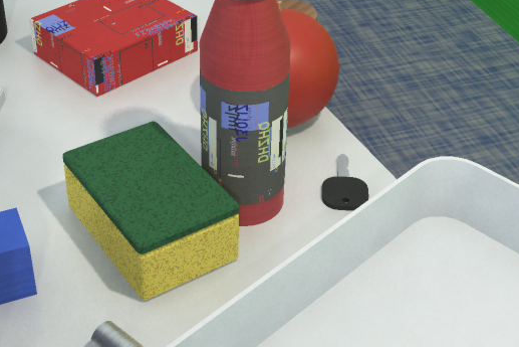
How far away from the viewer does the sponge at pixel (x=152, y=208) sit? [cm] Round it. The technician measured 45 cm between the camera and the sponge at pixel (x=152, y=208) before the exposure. 45 cm
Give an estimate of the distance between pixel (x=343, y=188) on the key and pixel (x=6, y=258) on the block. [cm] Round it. approximately 19 cm
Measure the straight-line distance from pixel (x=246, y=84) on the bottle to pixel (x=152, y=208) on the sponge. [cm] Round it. approximately 8 cm
